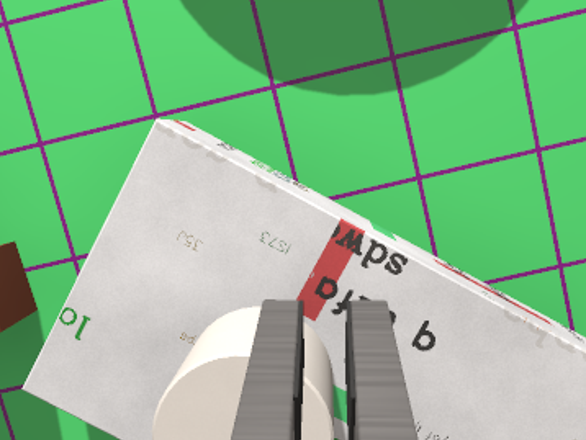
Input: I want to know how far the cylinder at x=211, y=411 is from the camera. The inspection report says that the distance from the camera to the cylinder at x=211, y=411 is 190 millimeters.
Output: 190 millimeters
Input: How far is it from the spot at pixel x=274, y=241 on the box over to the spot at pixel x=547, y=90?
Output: 135 millimeters
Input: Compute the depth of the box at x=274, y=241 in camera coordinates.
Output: 234 millimeters
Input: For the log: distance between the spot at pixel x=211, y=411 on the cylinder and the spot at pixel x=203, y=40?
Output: 158 millimeters
